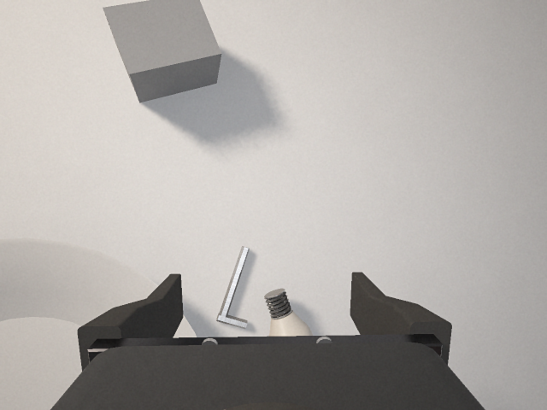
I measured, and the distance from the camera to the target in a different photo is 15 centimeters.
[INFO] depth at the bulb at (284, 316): 21.5 centimeters
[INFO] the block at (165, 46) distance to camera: 20.1 centimeters
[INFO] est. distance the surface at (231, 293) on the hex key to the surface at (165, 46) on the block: 17.8 centimeters
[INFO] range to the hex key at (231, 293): 22.6 centimeters
